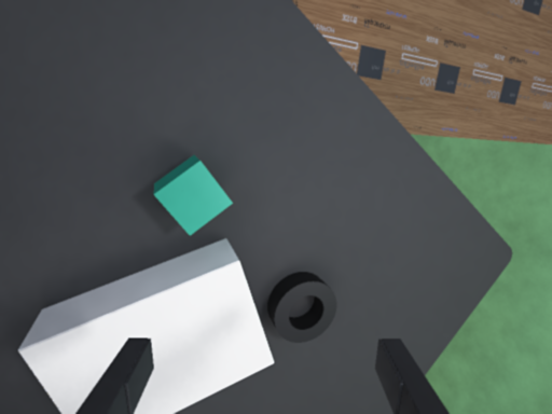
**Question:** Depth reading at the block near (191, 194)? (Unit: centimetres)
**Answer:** 20.1 cm.

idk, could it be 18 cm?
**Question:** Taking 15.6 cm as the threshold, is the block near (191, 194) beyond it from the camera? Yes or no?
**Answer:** Yes.

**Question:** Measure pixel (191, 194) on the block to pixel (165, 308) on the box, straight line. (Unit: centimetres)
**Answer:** 7.3 cm.

